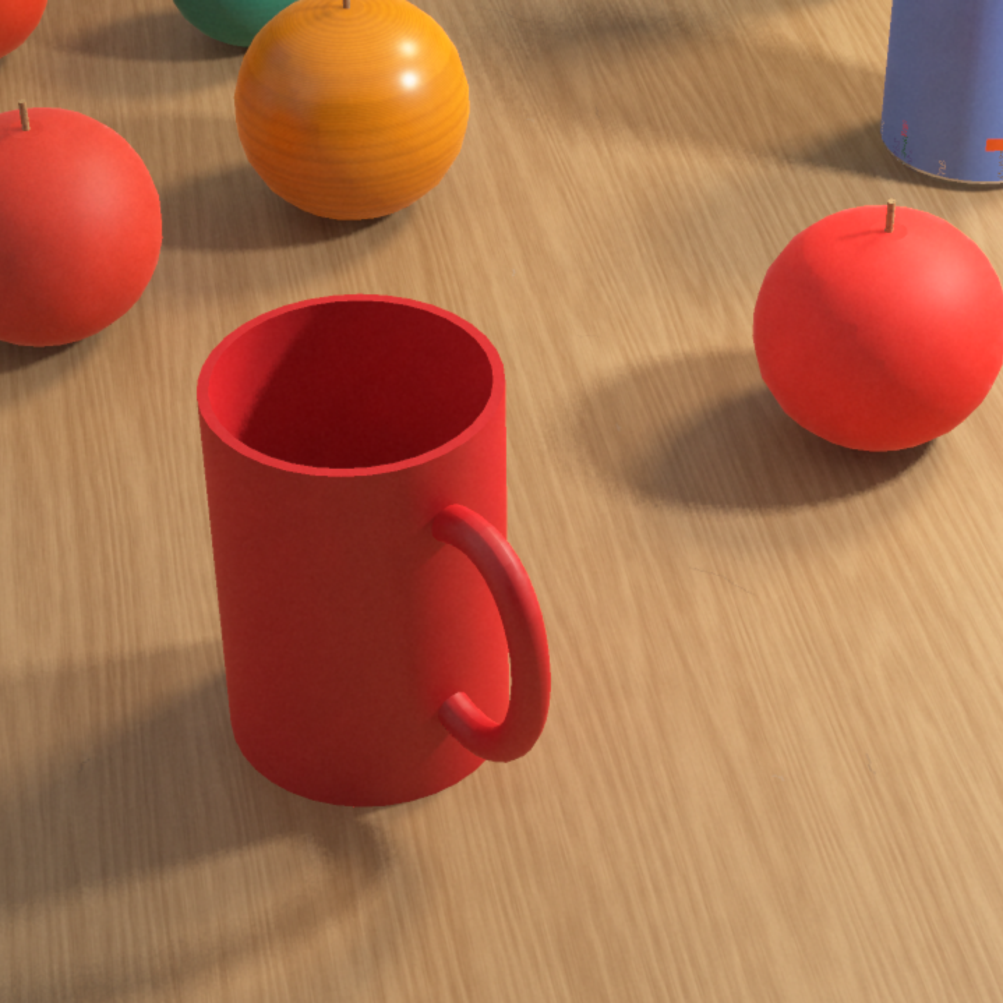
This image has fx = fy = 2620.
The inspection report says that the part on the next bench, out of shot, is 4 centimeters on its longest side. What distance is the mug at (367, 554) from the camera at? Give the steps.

Real size ≈ 13.5 cm
Opposite edges: (348, 295), (402, 803)
Apparent size = √((402 − 348)² + (803 − 295)²) = 511 px
Distance from the camera = focal length × real size / apparent size = 2620 × 13.5 / 511 = 69.2 cm
